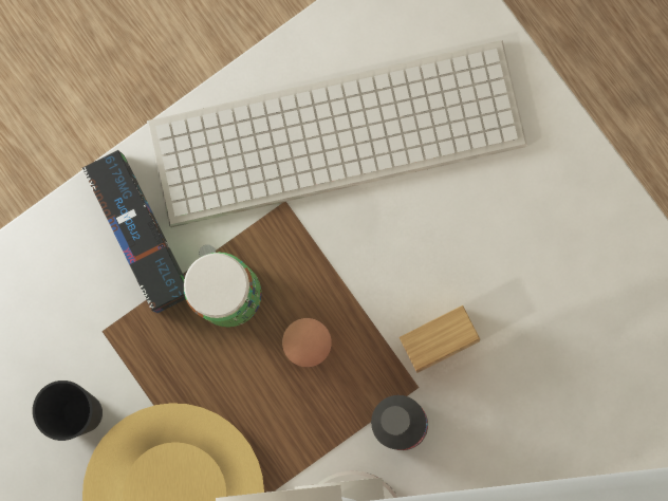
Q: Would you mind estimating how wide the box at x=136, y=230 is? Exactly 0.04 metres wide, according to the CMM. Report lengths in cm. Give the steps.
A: Actual size ≈ 4.0 cm (your figure)
There's nothing to calculate: the width is 4.0 cm.
